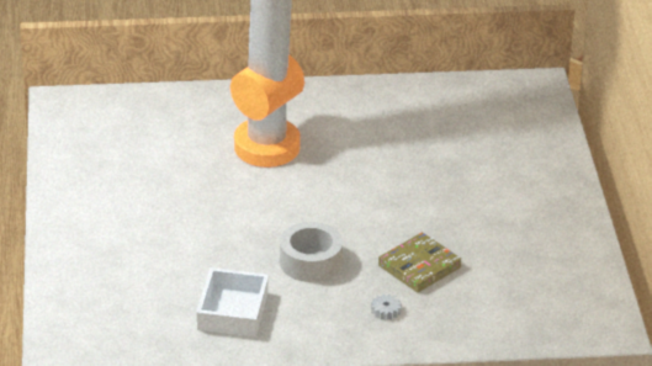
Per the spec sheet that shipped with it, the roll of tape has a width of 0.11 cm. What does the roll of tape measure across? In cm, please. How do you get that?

0.11 cm can't be right, so I'll go by the picture.
Distance from the camera ≈ 404.6 cm
Edge pixels: (280, 252), (342, 252)
Span in pixels = 342 - 280 = 62 px
Focal length ≈ 2310 px
Actual span = distance from the camera × span in pixels / focal length = 404.6 × 62 / 2310 = 10.9 cm
